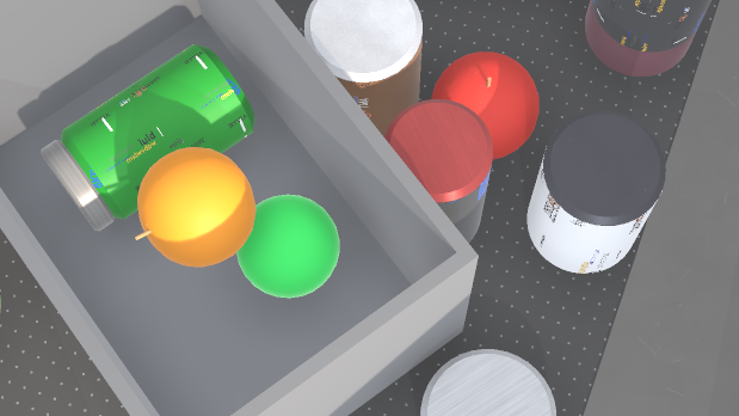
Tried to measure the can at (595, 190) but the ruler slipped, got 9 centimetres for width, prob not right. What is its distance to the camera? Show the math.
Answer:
Actual size ≈ 7.0 cm
Endpoints: (541, 165), (646, 218)
Apparent size = √((646 - 541)² + (218 - 165)²) = 118 px
Focal length ≈ 1380 px
Depth = focal length · actual size / apparent size = 1380 · 7.0 / 118 = 81.9 cm
